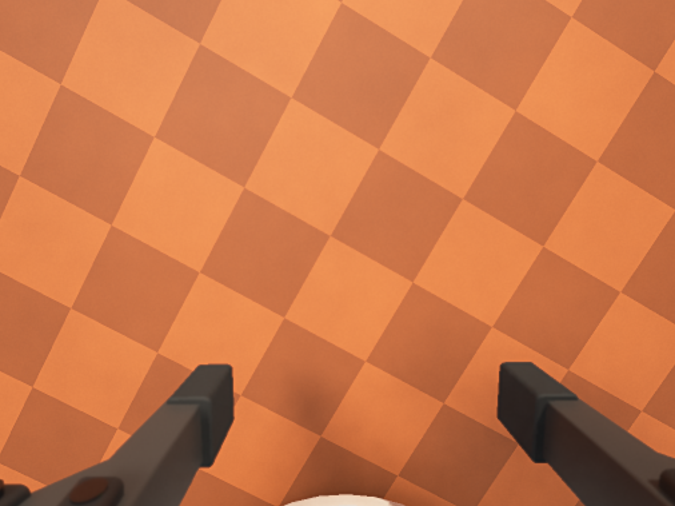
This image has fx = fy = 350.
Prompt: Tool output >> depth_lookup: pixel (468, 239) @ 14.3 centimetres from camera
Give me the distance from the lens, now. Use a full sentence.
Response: The distance between the lens and pixel (468, 239) is 14.3 centimetres.

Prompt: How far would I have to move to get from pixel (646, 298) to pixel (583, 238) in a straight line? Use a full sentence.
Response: The Euclidean distance from pixel (646, 298) to pixel (583, 238) measures 3.9 centimetres.

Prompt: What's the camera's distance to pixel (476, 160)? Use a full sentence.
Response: The camera sees pixel (476, 160) at a depth of 13.9 centimetres.

